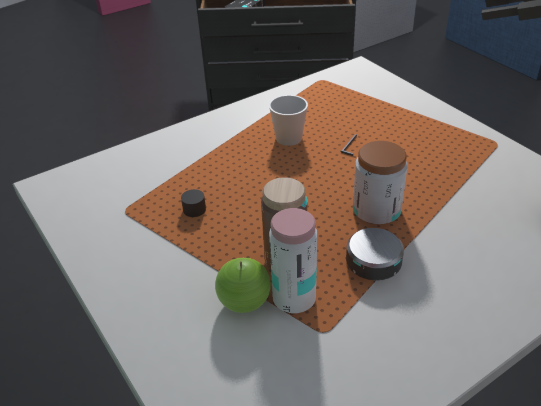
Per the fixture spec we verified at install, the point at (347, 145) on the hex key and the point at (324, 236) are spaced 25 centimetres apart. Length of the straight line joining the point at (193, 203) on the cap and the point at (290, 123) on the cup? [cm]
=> 25.1 cm
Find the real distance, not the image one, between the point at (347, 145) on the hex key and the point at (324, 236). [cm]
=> It comes to 25 cm.
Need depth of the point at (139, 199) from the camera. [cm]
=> 103.6 cm.
